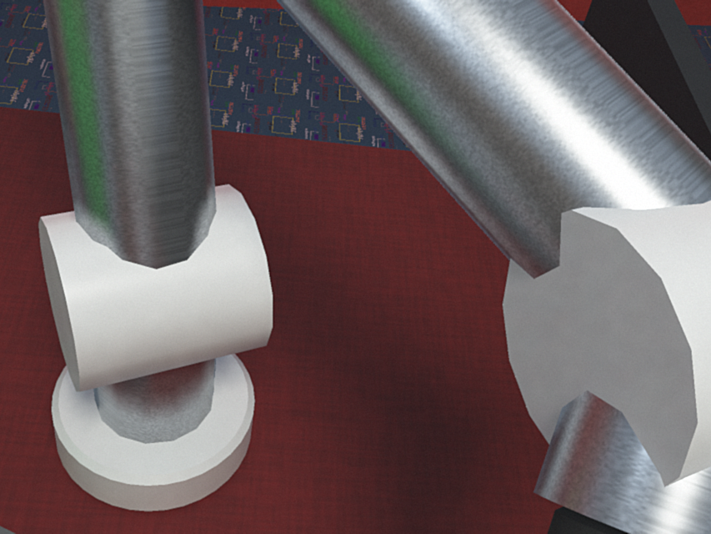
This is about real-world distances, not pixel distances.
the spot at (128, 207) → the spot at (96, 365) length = 0.076 m
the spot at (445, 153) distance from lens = 0.289 m
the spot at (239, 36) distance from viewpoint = 2.531 m
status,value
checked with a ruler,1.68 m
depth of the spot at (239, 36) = 1.68 m
